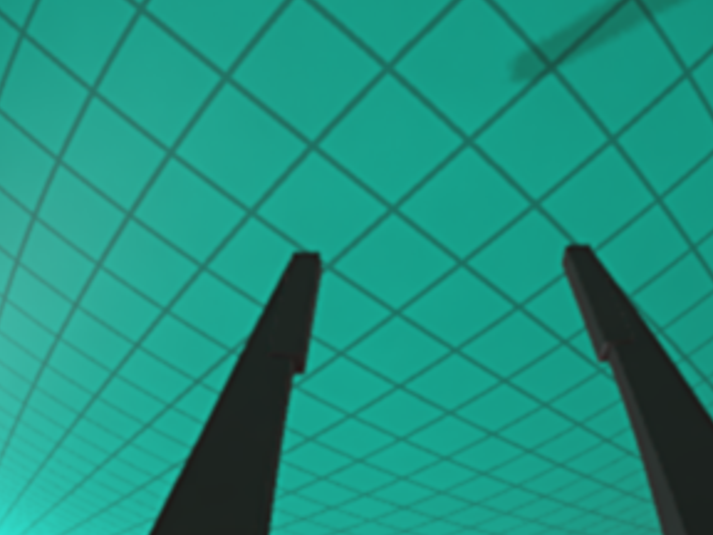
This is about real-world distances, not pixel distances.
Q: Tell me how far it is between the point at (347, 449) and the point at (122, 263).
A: approx. 14.8 centimeters
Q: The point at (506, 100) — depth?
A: approx. 13.3 centimeters
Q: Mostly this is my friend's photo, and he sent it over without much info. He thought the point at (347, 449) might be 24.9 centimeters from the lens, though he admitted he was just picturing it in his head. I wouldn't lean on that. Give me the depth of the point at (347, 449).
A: approx. 25.7 centimeters
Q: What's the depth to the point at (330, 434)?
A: approx. 24.8 centimeters
